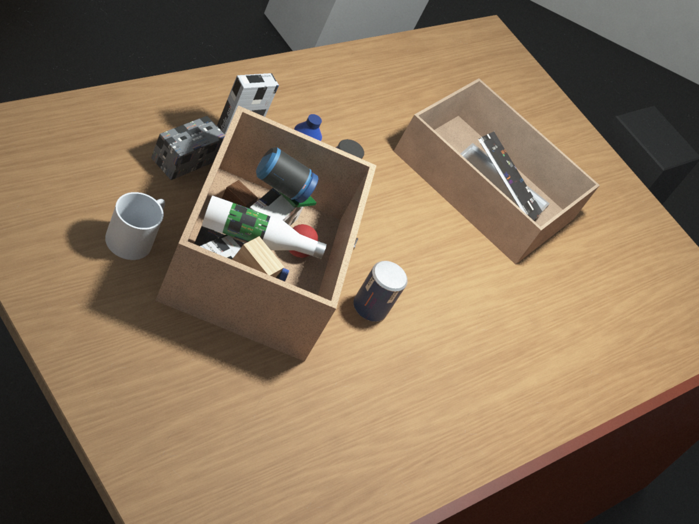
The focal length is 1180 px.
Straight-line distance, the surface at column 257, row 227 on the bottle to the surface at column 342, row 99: 65 cm.
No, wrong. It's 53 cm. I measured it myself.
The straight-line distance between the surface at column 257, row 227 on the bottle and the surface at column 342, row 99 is 53 cm.
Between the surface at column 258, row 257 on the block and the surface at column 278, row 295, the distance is 7 cm.
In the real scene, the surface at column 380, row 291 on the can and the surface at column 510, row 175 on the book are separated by 42 cm, point to point.
